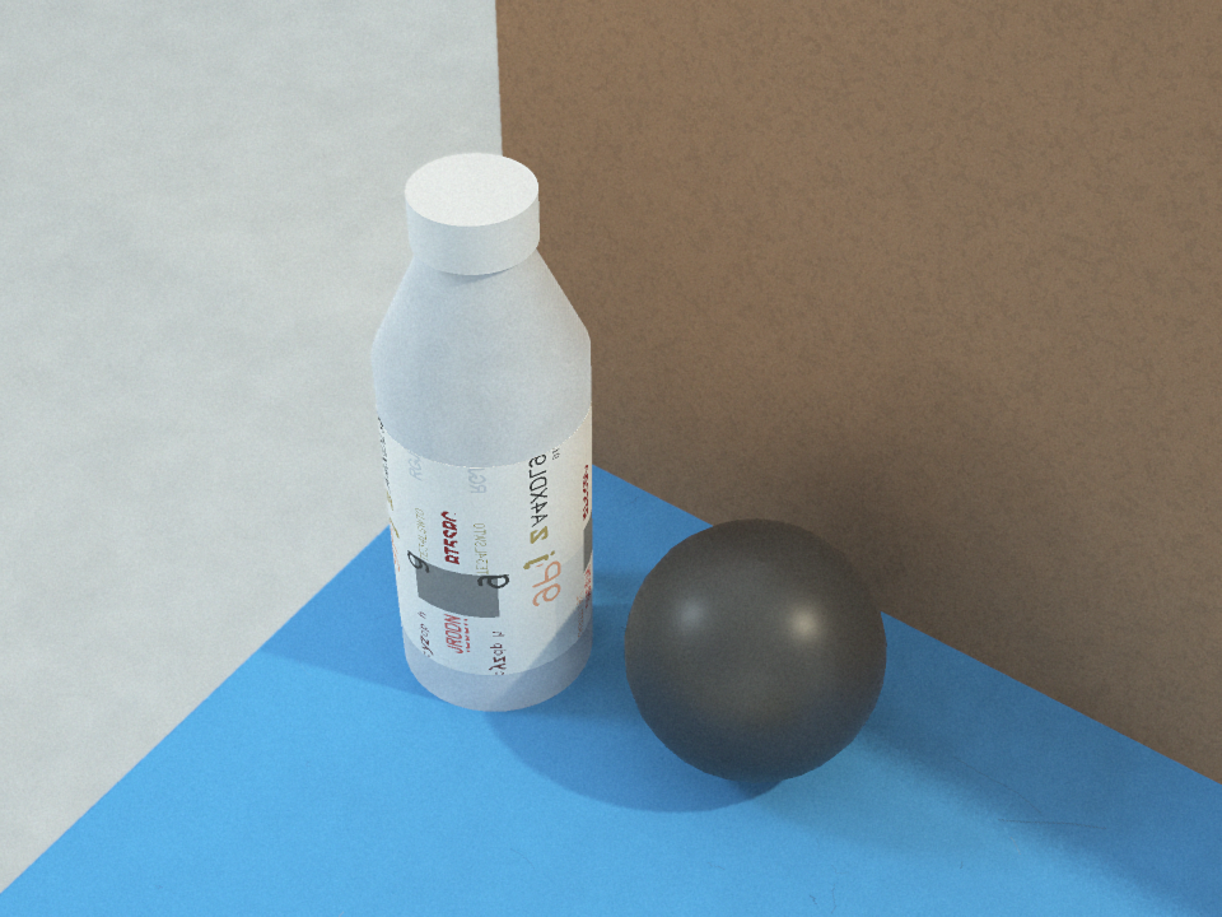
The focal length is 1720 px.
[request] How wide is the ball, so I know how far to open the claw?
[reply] 64 mm
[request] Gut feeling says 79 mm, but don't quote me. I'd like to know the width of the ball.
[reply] 64 mm
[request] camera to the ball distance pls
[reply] 405 mm
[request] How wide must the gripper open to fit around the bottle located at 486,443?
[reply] 51 mm
